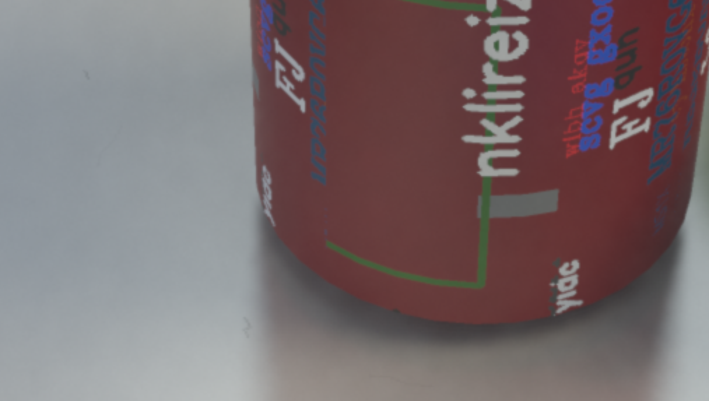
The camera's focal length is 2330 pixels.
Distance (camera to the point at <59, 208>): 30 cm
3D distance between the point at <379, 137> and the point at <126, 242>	4.7 cm
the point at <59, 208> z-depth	30 cm
